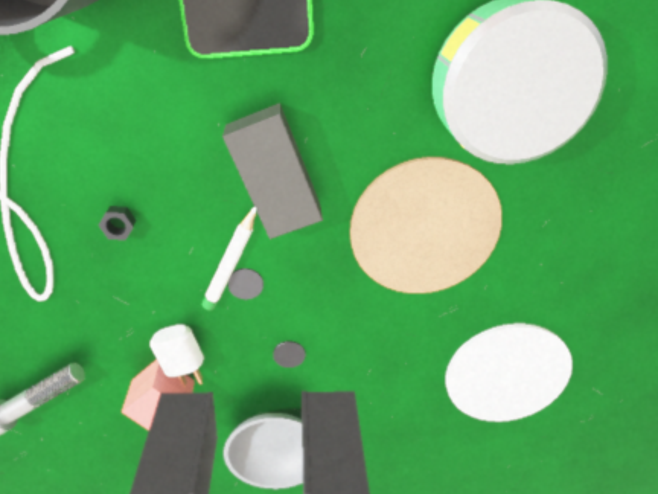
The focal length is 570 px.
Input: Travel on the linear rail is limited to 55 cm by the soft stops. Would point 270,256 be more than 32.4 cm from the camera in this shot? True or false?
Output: true
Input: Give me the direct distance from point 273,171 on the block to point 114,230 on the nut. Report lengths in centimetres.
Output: 11.6 cm
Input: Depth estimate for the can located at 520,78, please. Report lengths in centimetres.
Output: 31 cm
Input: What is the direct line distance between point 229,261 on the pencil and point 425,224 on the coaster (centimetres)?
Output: 13.2 cm
